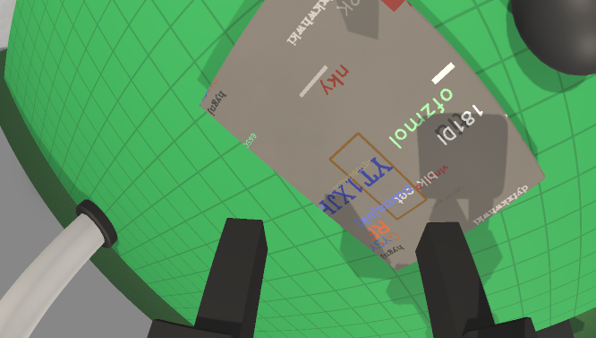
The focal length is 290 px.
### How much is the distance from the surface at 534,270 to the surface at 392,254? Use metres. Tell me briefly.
Close to 0.154 m.

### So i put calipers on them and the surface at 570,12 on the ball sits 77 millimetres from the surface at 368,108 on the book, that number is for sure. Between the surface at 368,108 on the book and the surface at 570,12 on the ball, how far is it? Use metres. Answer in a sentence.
I'll go with the given 0.077 m.

